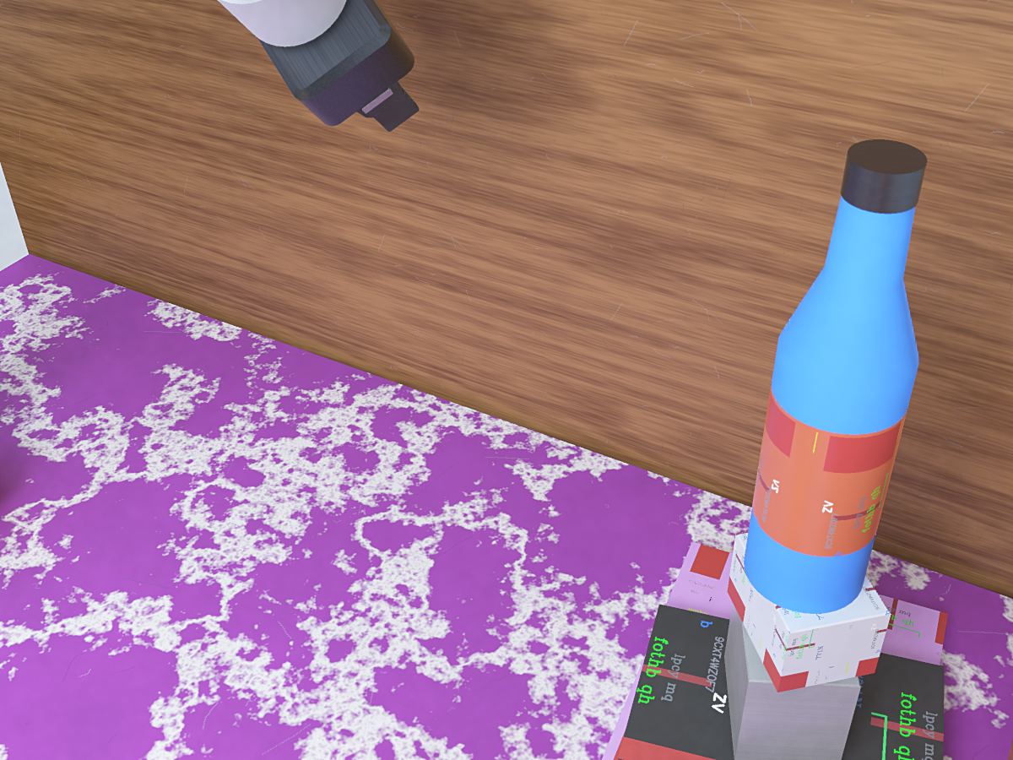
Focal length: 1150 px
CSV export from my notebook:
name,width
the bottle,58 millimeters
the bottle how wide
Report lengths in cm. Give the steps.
Physical size = 5.8 cm, as given
There's nothing to calculate: the width is 5.8 cm.
